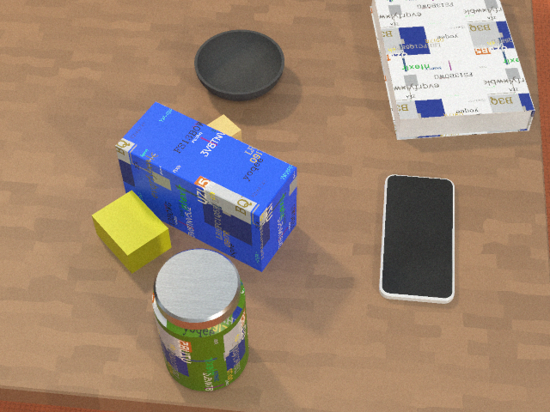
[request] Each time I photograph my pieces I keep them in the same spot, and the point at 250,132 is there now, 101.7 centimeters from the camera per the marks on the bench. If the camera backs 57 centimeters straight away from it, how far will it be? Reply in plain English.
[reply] That would be 158.7 centimeters.
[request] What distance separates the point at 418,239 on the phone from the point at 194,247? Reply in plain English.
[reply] It comes to 21.2 centimeters.
